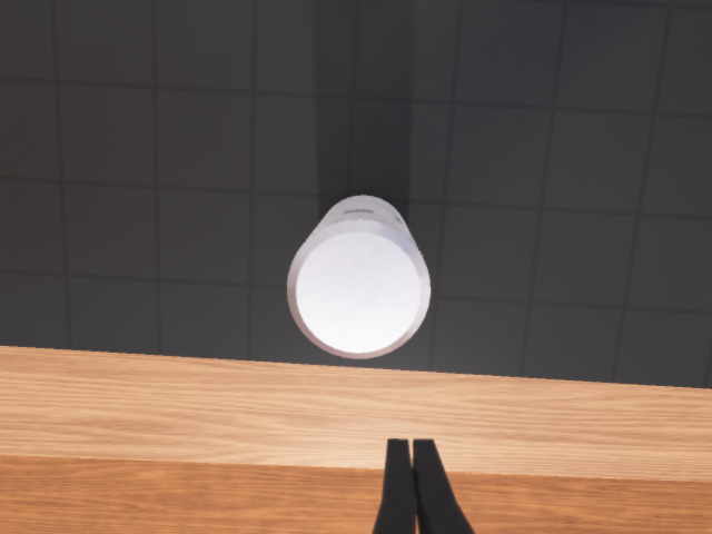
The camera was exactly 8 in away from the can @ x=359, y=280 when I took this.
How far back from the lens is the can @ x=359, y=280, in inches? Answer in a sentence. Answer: Measured from the camera, the can @ x=359, y=280 is 8 in away.
